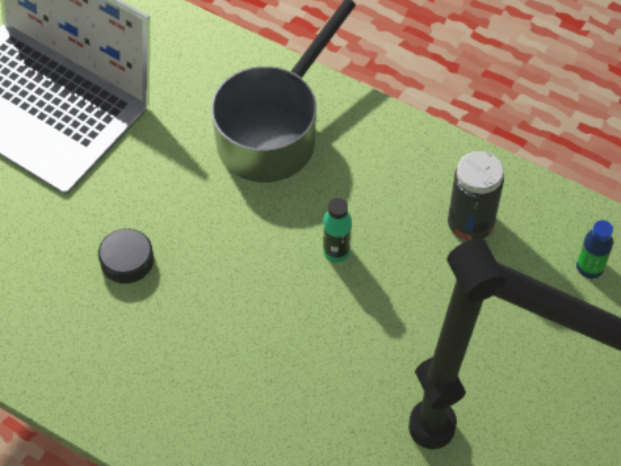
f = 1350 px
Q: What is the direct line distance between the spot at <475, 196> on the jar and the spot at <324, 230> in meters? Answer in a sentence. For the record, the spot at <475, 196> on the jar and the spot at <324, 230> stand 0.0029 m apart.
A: I think there's been a mix-up: it looks like 0.24 m, not 0.0029 m.
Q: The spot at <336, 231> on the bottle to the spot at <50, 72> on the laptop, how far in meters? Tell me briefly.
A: roughly 0.62 m
